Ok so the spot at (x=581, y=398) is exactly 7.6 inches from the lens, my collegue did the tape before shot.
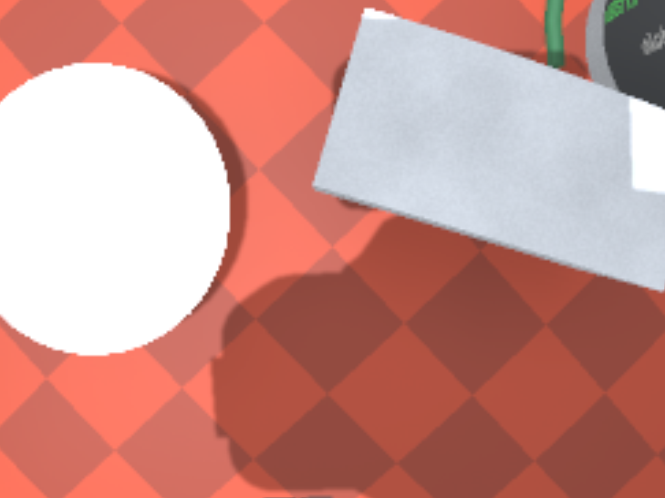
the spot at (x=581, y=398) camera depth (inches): 7.6
